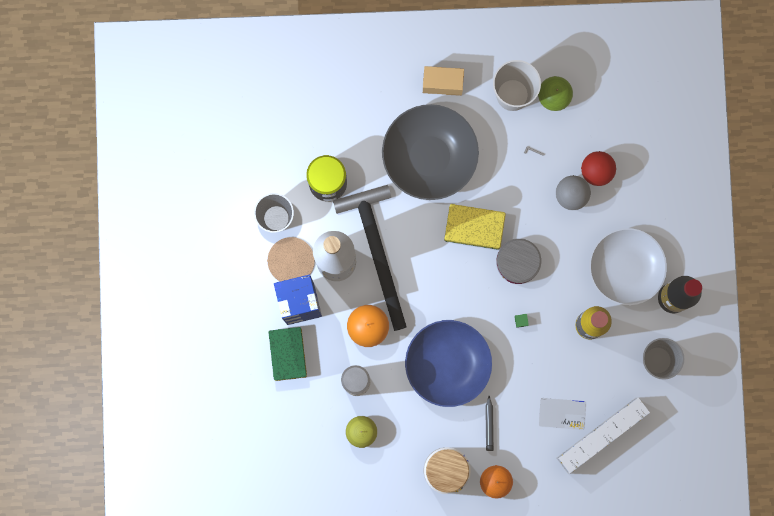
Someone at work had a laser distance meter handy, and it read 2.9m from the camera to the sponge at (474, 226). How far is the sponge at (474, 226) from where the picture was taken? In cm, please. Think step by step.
Distance from the camera ≈ 290.0 cm (your figure)
There's nothing to calculate: the depth is 290.0 cm.
